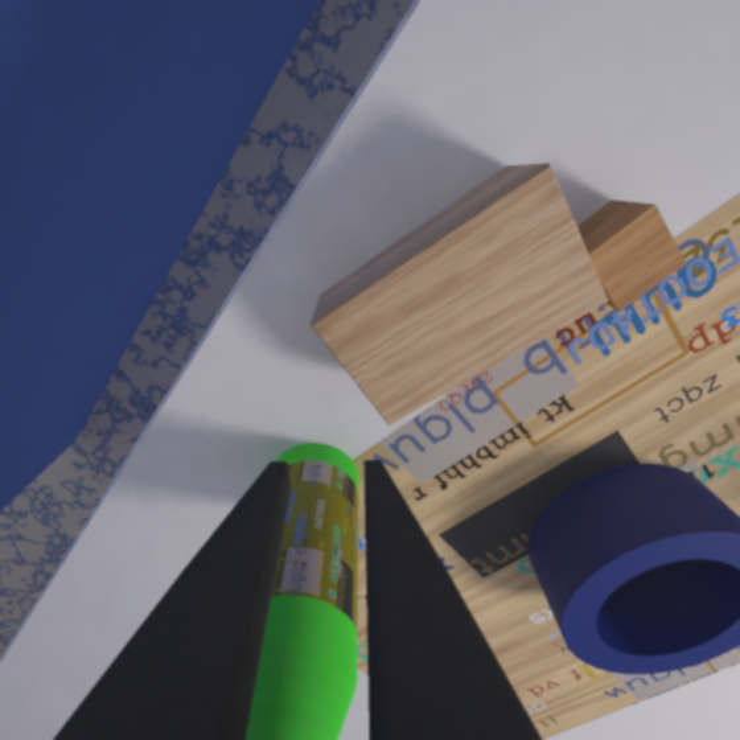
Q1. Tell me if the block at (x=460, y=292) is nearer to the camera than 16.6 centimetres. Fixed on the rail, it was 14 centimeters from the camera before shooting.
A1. yep

